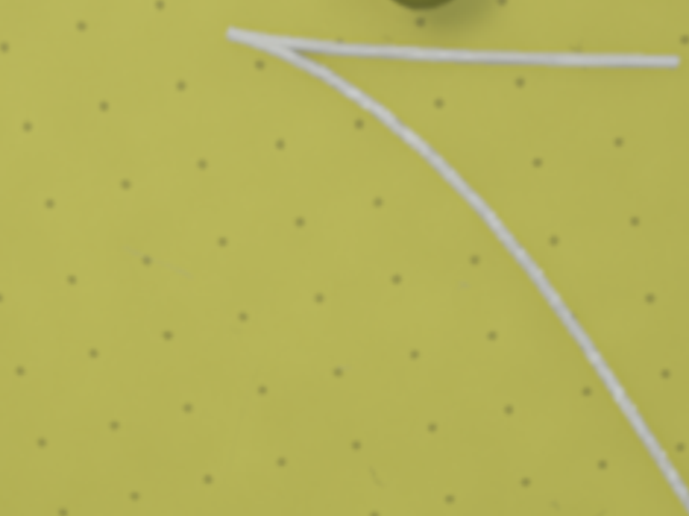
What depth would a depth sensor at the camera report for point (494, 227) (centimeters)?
36
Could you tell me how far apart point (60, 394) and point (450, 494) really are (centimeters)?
11
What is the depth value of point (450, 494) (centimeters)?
38
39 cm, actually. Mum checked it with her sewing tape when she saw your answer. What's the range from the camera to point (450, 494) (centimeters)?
39
